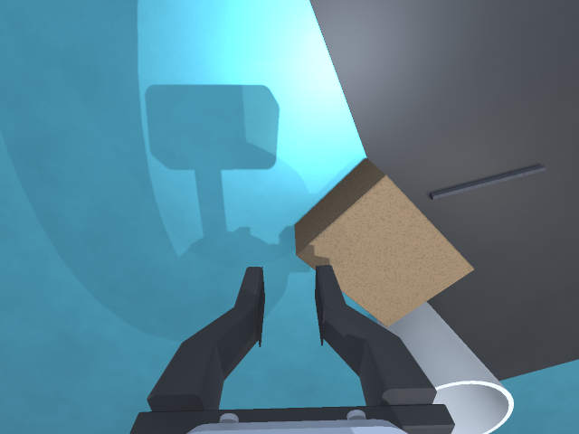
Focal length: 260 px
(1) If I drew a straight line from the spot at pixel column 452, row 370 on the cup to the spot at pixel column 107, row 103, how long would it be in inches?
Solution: My estimate is 10.6 in.
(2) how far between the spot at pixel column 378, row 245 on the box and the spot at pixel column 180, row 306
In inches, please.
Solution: Just about 7.2 in.
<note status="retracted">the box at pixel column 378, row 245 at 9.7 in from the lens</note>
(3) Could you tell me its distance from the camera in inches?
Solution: It's roughly 6.3 in from the lens.
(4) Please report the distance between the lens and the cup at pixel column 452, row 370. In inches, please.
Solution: Its depth is about 6.3 in.
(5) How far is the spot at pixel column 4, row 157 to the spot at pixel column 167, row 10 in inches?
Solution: Around 5.9 in.
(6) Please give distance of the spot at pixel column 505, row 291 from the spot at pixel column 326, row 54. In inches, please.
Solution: About 9.6 in, straight-line.
